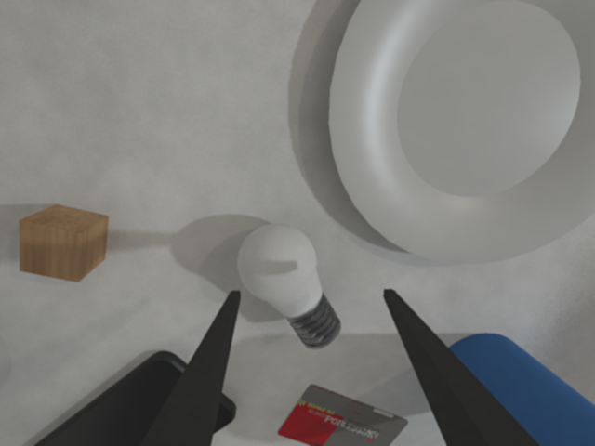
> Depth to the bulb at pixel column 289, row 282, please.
The z-distance from the camera to the bulb at pixel column 289, row 282 is 15.5 cm.
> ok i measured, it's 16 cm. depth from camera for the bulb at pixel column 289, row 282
The camera is separated from the bulb at pixel column 289, row 282 by 16 cm.
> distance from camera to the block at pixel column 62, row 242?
The block at pixel column 62, row 242 has a depth from the camera of 16.2 cm.
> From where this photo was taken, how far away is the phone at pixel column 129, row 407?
The camera sees the phone at pixel column 129, row 407 at a depth of 22.5 cm.
